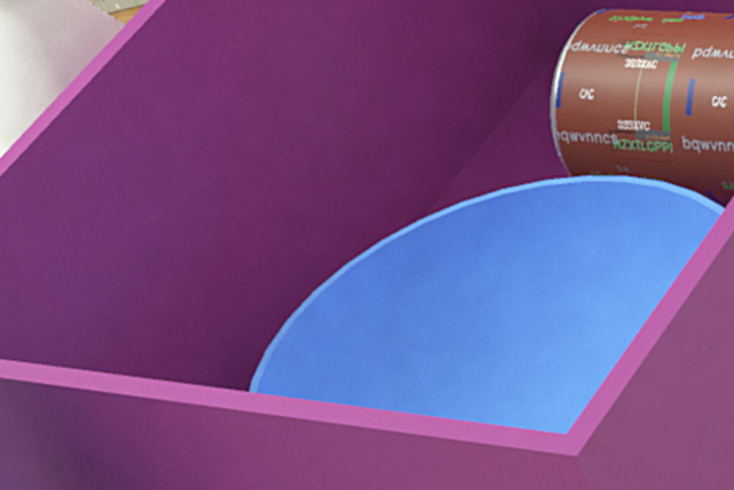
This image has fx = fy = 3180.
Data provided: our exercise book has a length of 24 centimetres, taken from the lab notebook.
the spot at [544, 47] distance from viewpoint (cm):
136.2
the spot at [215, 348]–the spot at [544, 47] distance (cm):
24.2
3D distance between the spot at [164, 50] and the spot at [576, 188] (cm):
16
